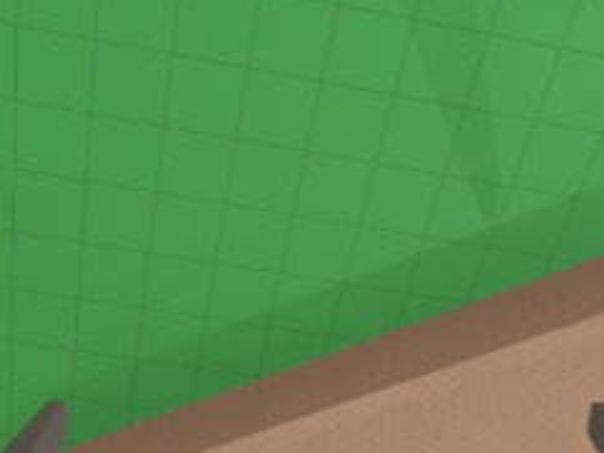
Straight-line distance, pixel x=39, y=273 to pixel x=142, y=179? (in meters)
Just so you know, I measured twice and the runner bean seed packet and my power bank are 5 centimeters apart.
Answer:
0.031 m
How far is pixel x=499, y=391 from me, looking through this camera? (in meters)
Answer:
0.16 m
